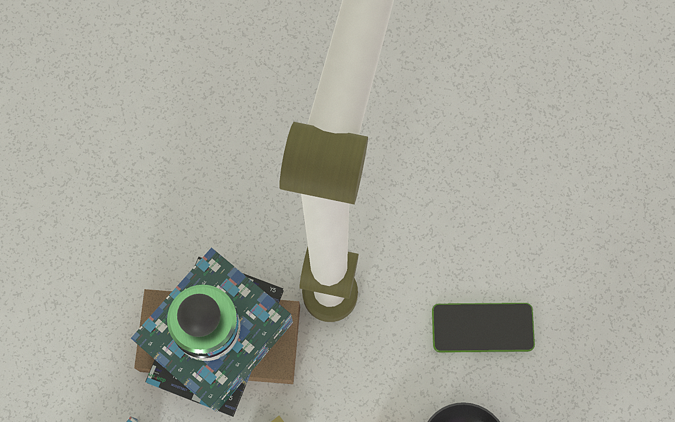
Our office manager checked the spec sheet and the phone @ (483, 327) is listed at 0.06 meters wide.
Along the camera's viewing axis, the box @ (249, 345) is 1.18 meters out.
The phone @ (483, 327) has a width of 0.06 meters.
